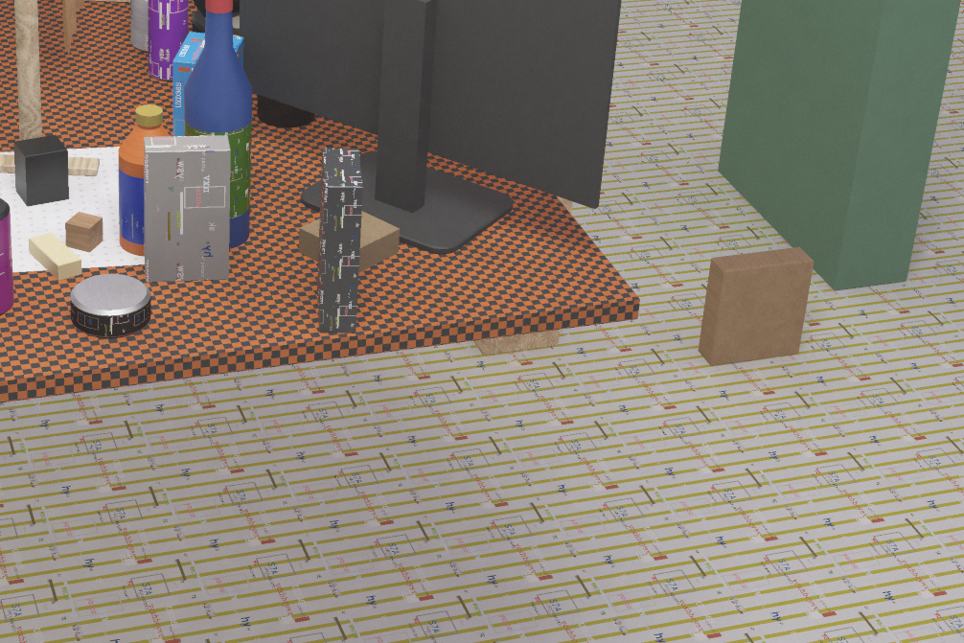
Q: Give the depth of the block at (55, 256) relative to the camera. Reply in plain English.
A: Roughly 7.7 ft from the viewpoint.
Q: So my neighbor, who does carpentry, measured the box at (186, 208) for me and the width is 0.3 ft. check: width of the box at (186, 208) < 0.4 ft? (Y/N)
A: Y.
